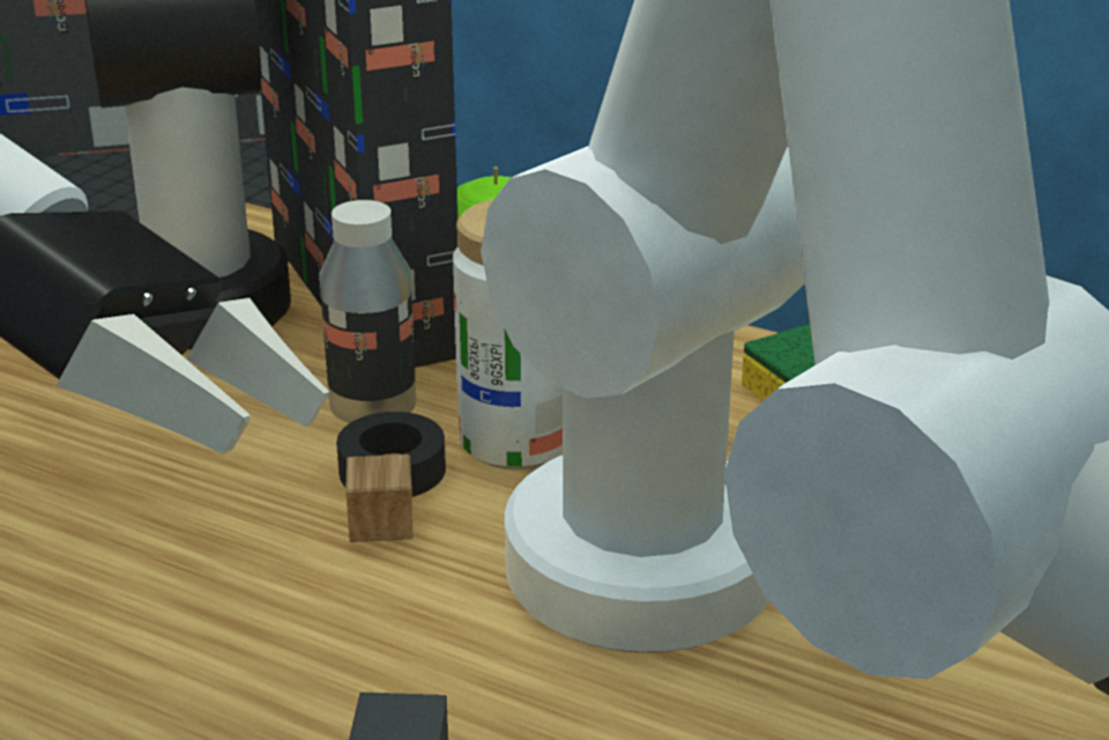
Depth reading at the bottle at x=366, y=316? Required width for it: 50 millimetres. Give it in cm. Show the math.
Actual size ≈ 4.6 cm
Edges: (323, 313), (411, 307)
Apparent size = √((411 - 323)² + (313 - 307)²) = 88 px
Focal length ≈ 1660 px
Depth = focal length × actual size / apparent size = 1660 × 4.6 / 88 = 86.8 cm
